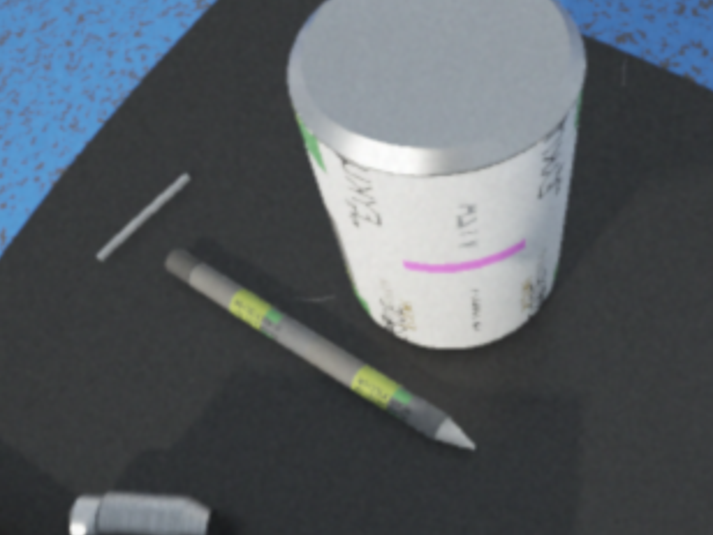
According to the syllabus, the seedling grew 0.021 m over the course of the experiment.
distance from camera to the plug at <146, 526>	0.24 m
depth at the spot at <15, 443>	0.287 m
